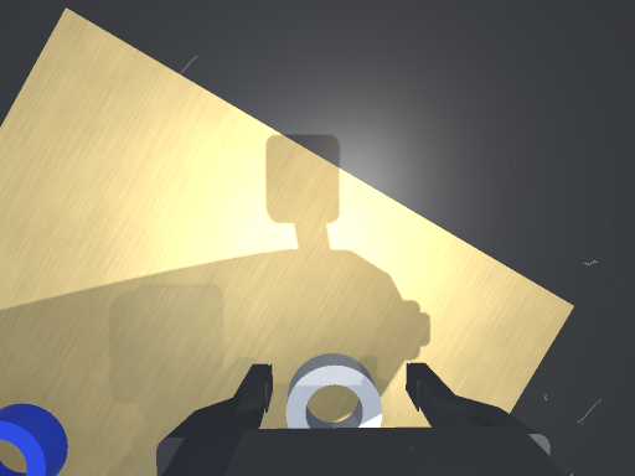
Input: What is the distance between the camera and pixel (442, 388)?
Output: The depth is 132mm.
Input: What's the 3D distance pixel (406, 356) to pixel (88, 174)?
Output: About 216mm.
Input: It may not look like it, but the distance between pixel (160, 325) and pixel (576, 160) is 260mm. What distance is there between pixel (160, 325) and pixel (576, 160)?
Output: It's 260mm.
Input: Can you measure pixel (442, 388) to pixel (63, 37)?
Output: Straight line: 258mm.
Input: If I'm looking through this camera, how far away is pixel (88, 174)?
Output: Depth: 212mm.
